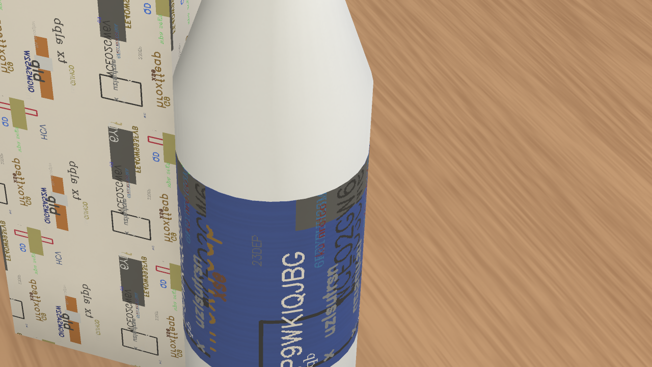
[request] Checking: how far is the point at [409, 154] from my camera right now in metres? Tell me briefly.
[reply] It's about 0.604 m away.
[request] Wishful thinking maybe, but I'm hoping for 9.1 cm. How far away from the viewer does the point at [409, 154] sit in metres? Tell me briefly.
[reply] Close to 0.604 m.
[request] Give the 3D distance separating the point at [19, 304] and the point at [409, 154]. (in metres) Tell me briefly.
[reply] Just about 0.197 m.
